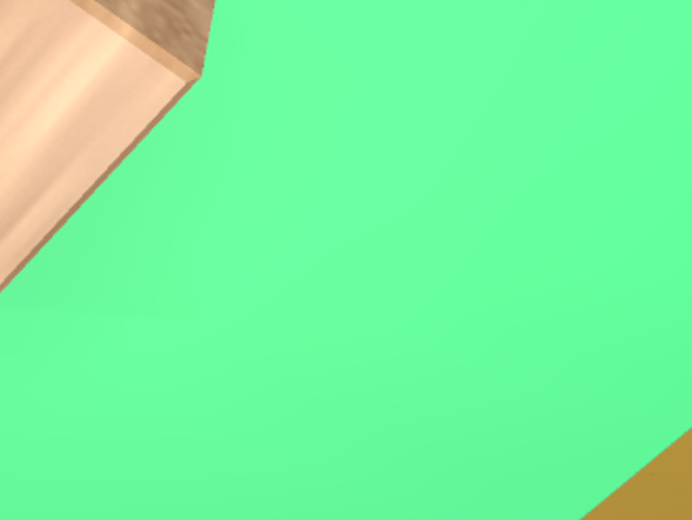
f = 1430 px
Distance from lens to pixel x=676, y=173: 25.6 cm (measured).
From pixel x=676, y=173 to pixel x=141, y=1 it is 10.2 cm.
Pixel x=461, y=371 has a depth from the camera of 28.8 cm.
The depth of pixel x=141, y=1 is 21.1 cm.
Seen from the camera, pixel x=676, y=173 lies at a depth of 25.6 cm.
